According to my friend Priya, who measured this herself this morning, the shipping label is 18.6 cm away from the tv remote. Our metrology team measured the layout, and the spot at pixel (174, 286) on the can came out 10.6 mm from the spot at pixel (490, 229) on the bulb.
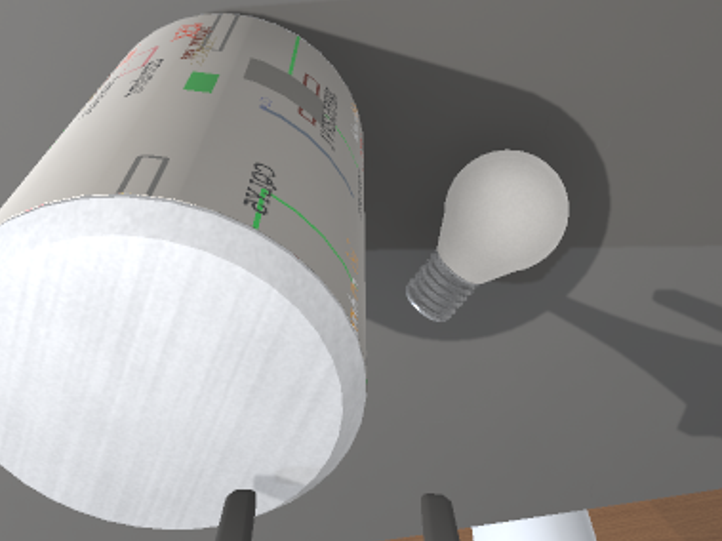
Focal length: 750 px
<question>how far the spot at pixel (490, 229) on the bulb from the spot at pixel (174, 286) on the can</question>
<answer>I think there's been a mix-up: it looks like 10.6 cm, not 10.6 mm.</answer>
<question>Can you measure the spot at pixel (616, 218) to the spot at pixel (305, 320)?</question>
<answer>14.6 cm</answer>
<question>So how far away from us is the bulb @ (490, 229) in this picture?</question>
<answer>19.7 cm</answer>
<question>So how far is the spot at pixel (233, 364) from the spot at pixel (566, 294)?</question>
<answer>15.4 cm</answer>
